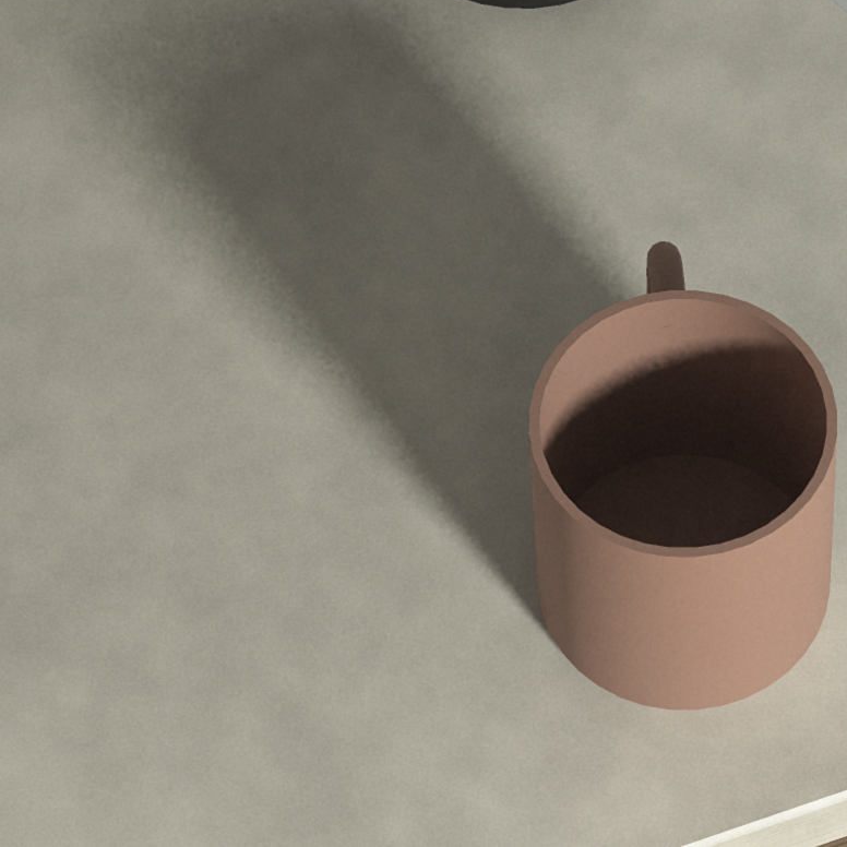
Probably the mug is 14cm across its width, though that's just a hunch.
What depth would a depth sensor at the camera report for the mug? Along the camera's viewing axis, the mug is 154cm out.
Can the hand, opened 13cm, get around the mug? yes
